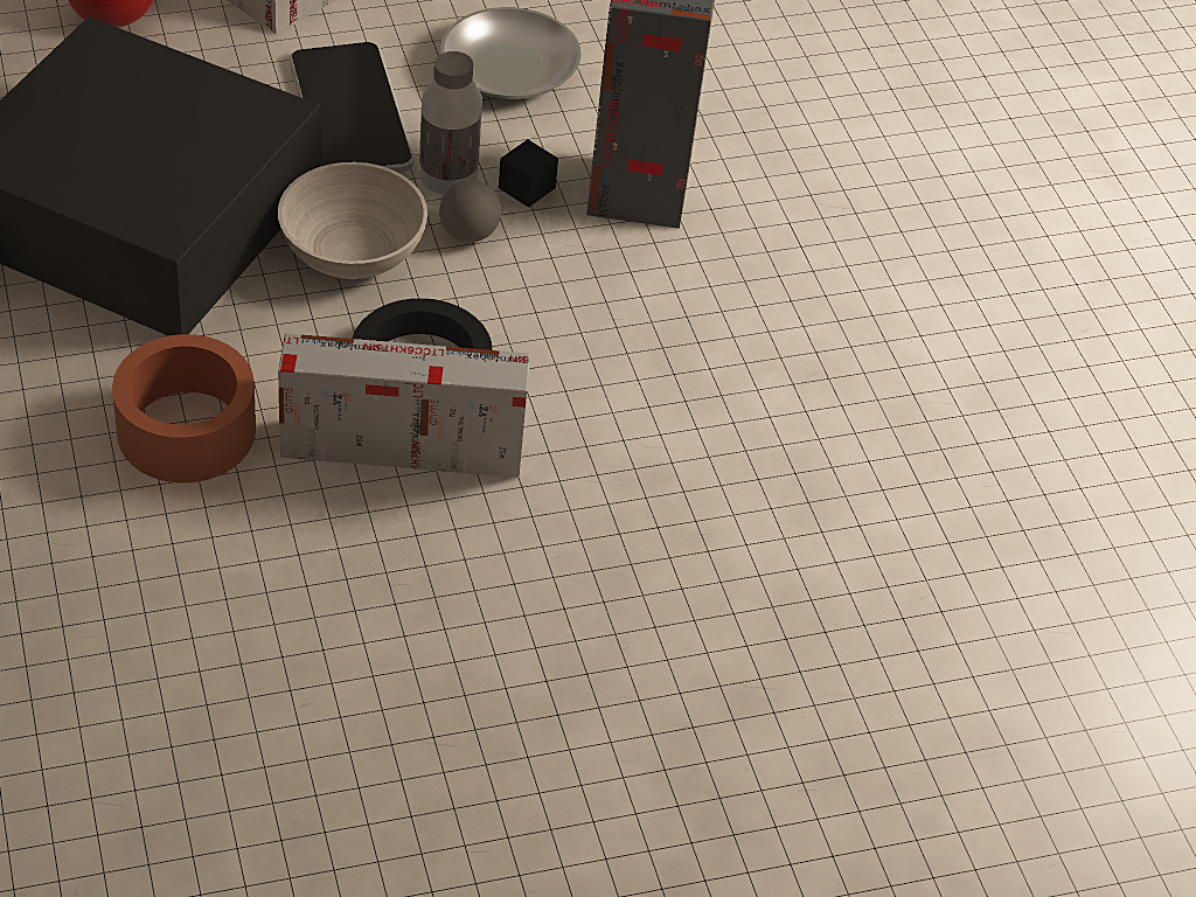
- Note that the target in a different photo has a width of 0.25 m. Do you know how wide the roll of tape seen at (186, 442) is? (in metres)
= 0.1
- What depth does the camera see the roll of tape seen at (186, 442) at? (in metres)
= 1.62
